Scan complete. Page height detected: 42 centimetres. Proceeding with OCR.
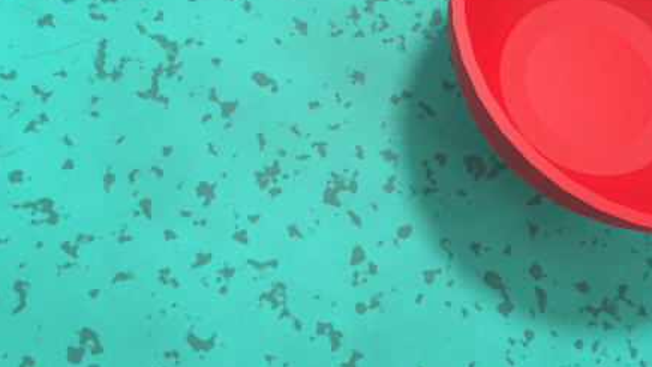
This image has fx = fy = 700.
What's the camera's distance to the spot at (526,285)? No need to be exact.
19 centimetres
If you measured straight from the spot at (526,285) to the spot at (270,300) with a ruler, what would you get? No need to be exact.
7 centimetres
